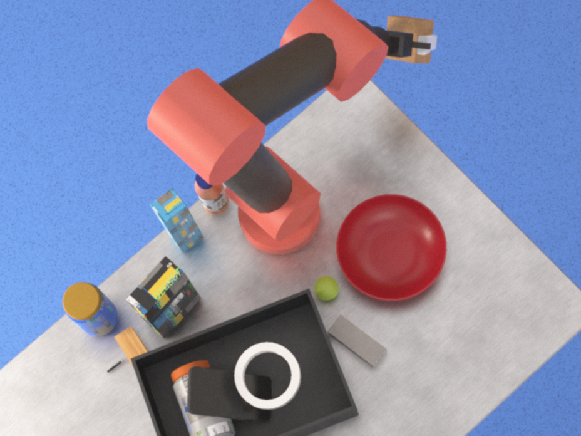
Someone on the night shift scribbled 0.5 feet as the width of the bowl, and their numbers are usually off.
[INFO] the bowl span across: 0.6 feet.
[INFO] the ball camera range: 7.1 feet.
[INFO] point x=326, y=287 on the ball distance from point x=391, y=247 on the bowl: 0.4 feet.
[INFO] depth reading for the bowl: 7.2 feet.
